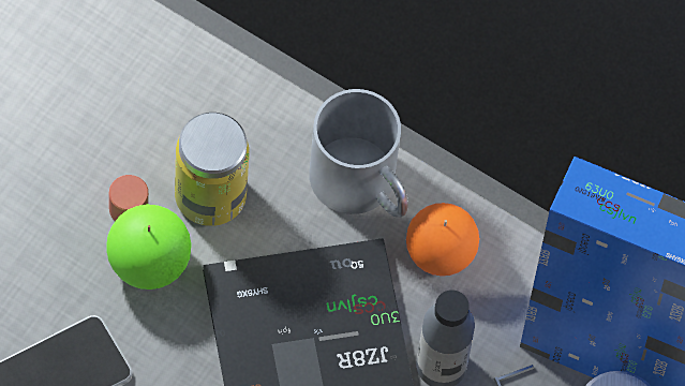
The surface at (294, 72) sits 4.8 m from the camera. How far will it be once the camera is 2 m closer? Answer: 2.8 m
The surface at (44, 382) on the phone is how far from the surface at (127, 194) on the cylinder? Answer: about 0.2 m
